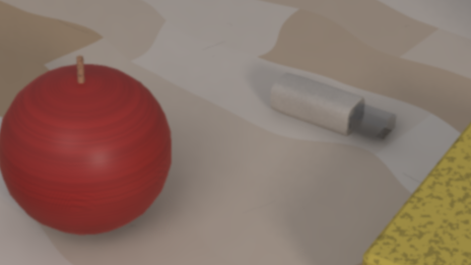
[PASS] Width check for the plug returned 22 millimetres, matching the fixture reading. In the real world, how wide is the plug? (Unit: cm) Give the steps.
Physical size ≈ 2.2 cm (your figure)
Answer: 2.2 cm
